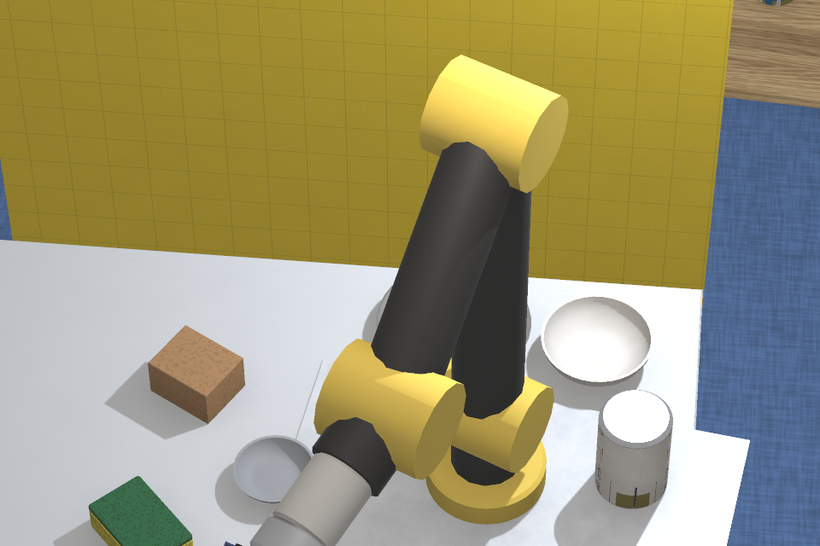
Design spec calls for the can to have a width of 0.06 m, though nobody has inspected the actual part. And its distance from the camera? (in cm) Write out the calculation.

Actual size ≈ 7.2 cm
Endpoints: (597, 447), (669, 451)
Apparent size = √((669 − 597)² + (451 − 447)²) = 72 px
Focal length ≈ 3210 px
Distance = focal length × actual size / apparent size = 3210 × 7.2 / 72 = 321.0 cm
